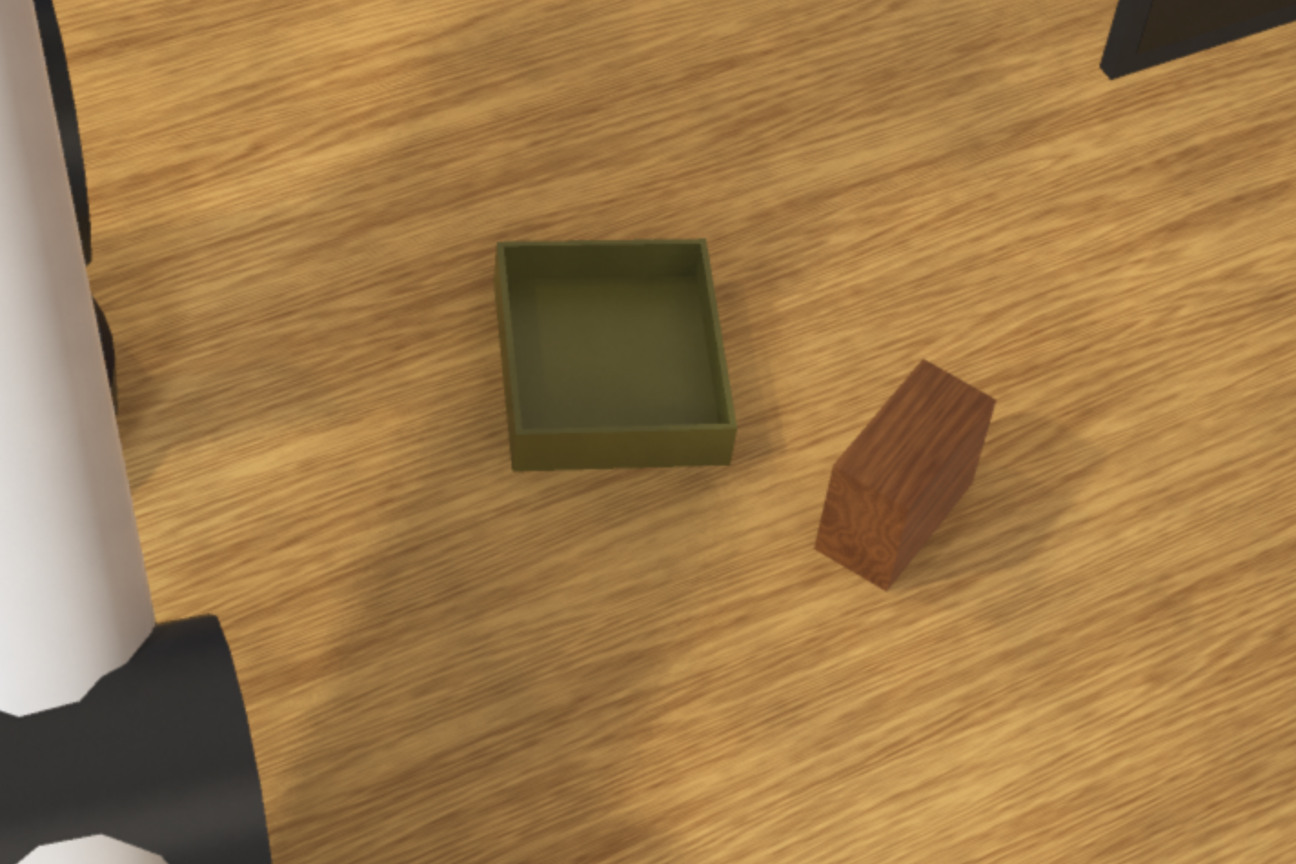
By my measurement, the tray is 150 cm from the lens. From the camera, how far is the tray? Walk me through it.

Depth = 150.0 cm, as given
No estimate is needed, so the answer is 150.0 cm.
